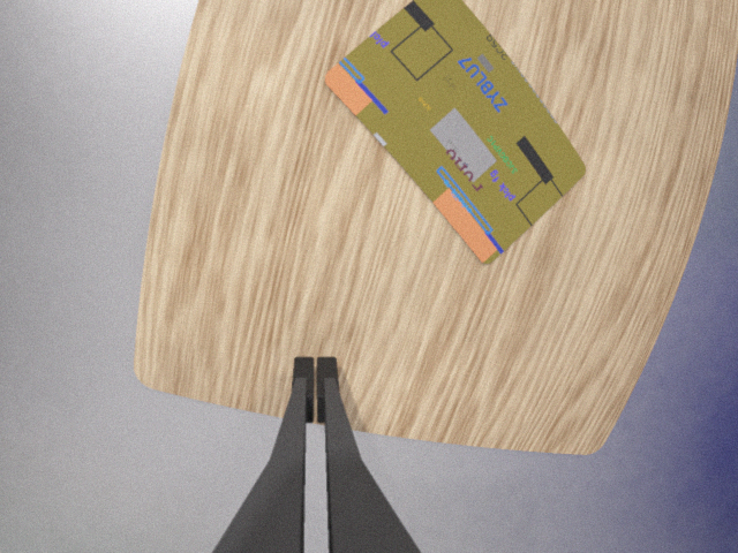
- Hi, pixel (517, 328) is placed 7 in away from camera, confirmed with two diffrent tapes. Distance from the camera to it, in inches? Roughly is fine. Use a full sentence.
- The distance between the lens and pixel (517, 328) is 7 in.
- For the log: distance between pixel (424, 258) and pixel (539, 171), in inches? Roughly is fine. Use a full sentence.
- Taking depth into account, pixel (424, 258) and pixel (539, 171) are 2 in apart.
